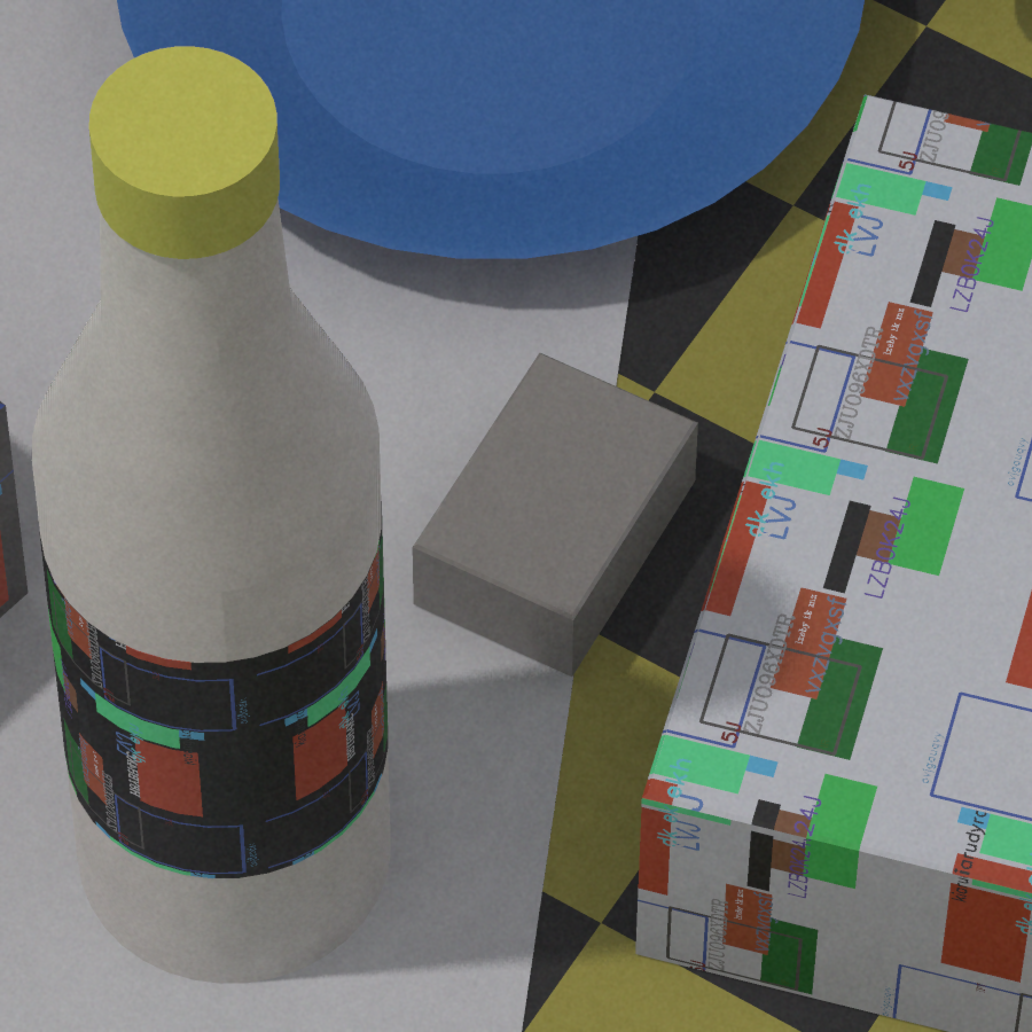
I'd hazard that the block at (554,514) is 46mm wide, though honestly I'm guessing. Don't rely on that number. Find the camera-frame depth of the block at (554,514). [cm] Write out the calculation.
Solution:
Physical size ≈ 3.9 cm
Edge pixels: (471, 460), (640, 566)
Size in the image = √((640 - 471)² + (566 - 460)²) = 199 px
Focal length ≈ 6090 px
Depth = focal length × physical size / size in the image = 6090 × 3.9 / 199 = 119.4 cm
